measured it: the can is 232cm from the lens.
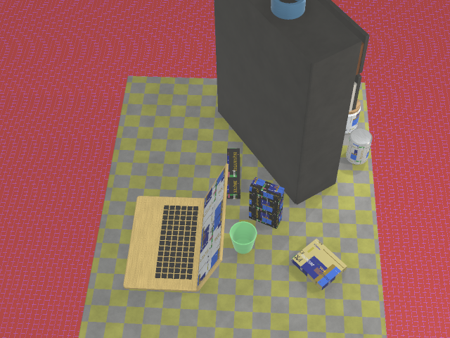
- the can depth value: 232cm
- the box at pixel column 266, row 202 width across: 11cm
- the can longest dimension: 12cm
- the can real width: 7cm
